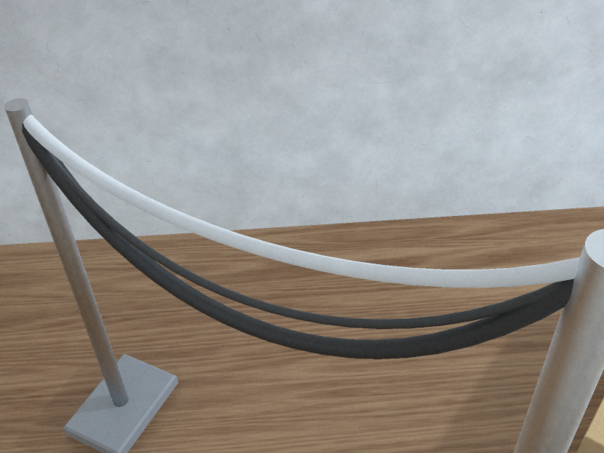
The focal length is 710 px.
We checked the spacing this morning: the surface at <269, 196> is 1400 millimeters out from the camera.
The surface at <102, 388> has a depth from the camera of 902 millimeters.
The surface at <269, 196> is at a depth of 1400 millimeters.
